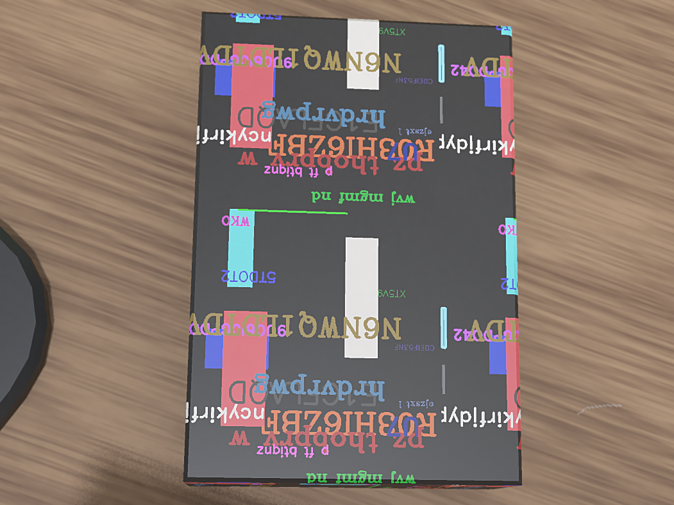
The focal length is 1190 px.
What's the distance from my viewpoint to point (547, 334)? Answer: I'd say 0.263 metres.
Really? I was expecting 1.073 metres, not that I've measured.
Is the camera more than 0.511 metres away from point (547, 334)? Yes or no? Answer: no
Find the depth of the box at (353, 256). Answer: Close to 0.233 metres.
